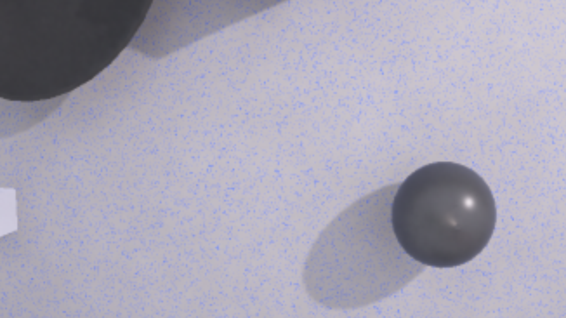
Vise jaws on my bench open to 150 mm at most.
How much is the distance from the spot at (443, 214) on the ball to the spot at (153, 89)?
approx 177 mm
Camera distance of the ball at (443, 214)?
Roughly 234 mm from the viewpoint.
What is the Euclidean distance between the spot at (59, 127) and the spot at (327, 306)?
199 mm or so.
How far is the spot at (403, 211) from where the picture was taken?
About 249 mm.
